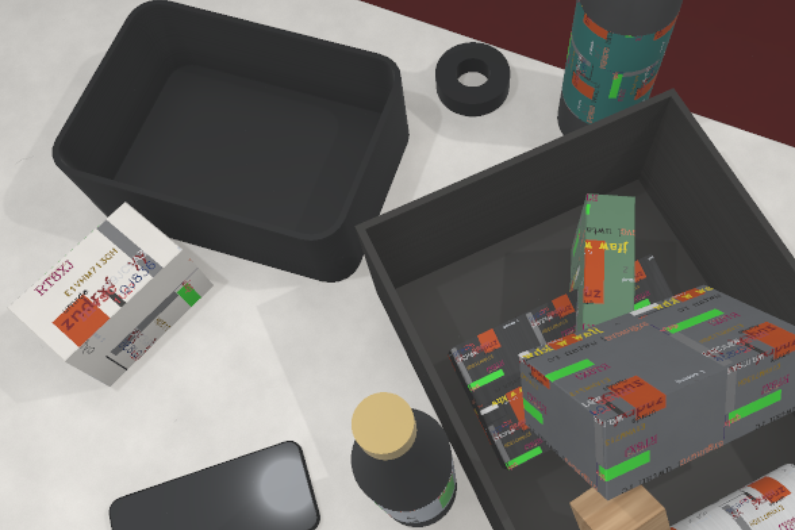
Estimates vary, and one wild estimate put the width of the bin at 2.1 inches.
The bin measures 10.1 inches across.
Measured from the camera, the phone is 21.7 inches away.
